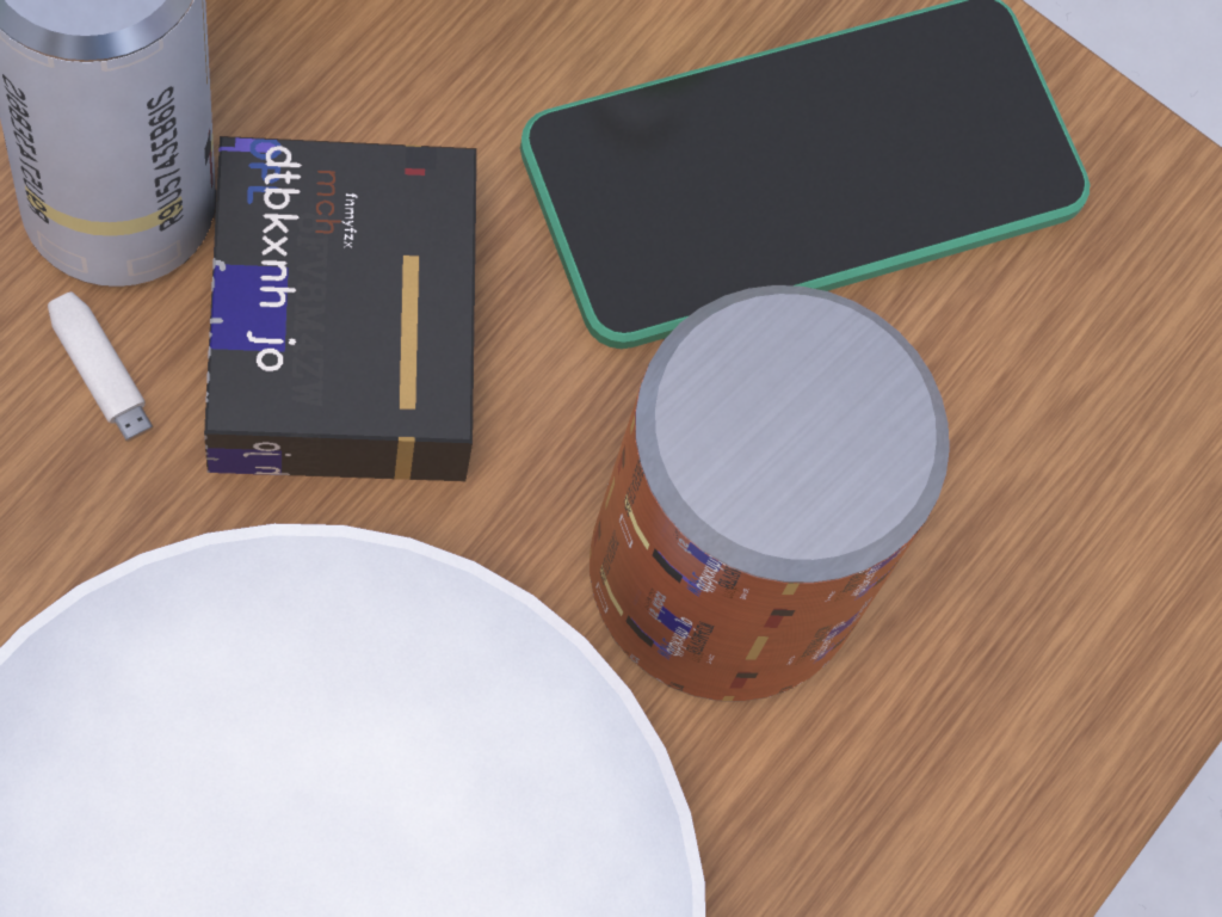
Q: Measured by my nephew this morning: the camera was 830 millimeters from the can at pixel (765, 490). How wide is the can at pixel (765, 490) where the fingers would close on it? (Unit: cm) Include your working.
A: Depth = 83.0 cm (given)
Edge pixels: (621, 447), (909, 543)
Size in pixels = √((909 − 621)² + (543 − 447)²) = 304 px
Focal length ≈ 2700 px
Real size = depth × size in pixels / focal length = 83.0 × 304 / 2700 = 9.3 cm
